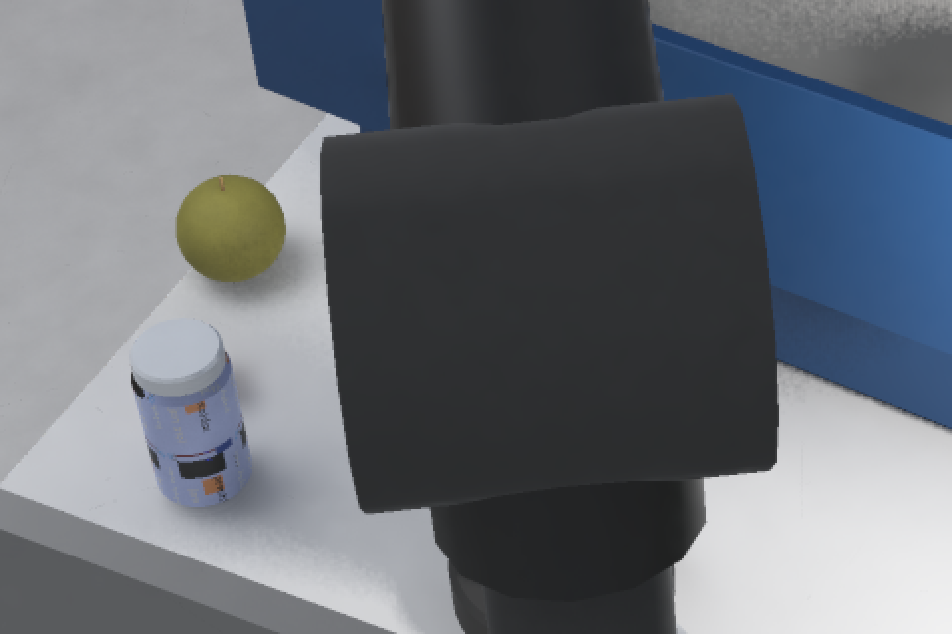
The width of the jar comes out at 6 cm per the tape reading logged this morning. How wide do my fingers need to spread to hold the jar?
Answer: 6 cm wide.
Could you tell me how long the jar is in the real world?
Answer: 12 cm.
